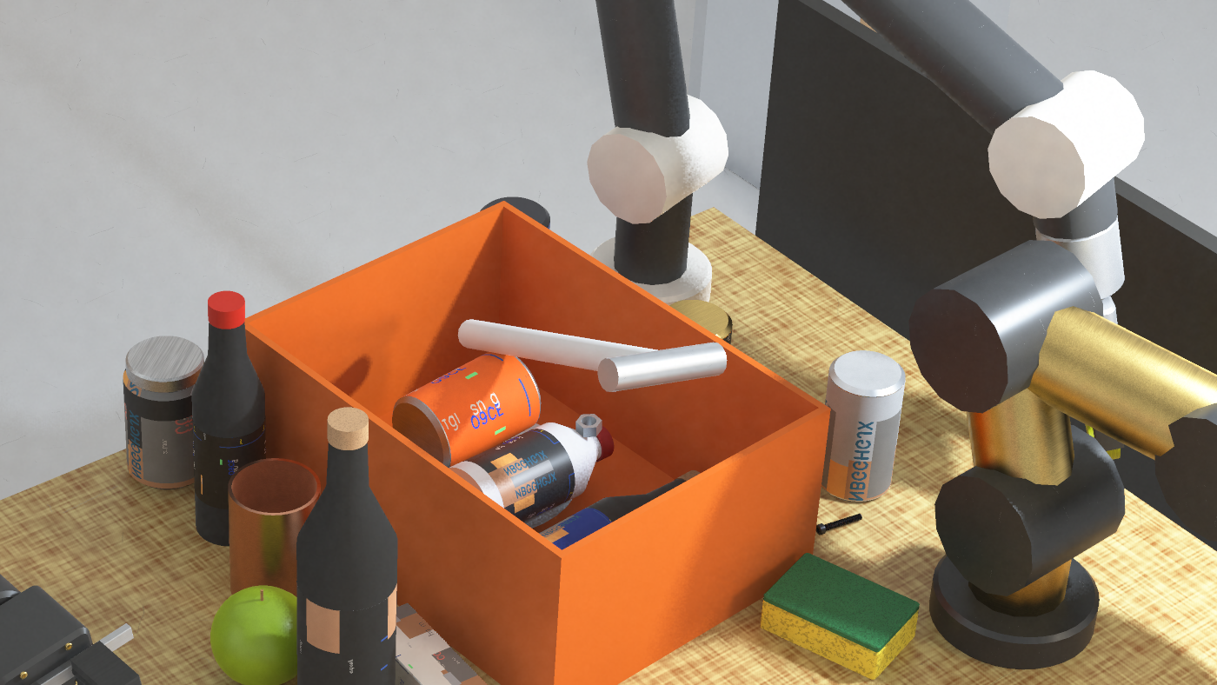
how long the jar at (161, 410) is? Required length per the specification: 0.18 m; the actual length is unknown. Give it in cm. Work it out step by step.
Distance from the camera ≈ 258.8 cm
Edge pixels: (153, 487), (166, 336)
Span in pixels = √((166 − 153)² + (487 − 336)²) = 152 px
Focal length ≈ 3020 px
True span = distance from the camera × span in pixels / focal length = 258.8 × 152 / 3020 = 13.0 cm
